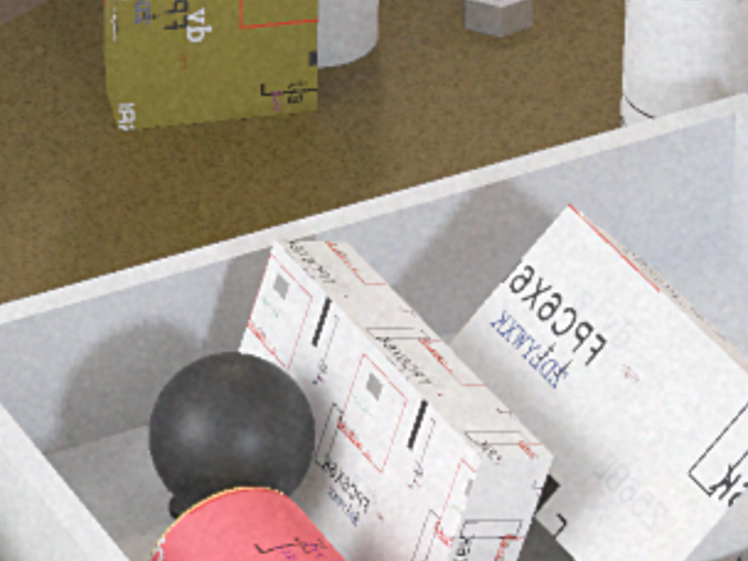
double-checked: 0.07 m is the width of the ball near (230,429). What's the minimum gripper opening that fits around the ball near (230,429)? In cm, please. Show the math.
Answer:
Real size = 7.0 cm (from the question)
There's nothing to calculate: the width is 7.0 cm.
